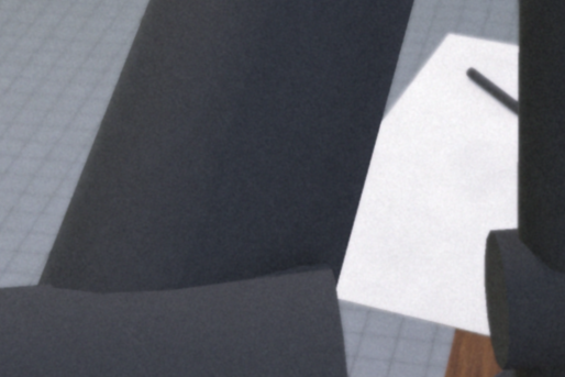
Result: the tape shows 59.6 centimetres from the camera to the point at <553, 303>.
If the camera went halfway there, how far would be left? 29.8 centimetres
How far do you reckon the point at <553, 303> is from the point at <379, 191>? 27.4 centimetres
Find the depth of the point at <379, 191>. 86.2 centimetres
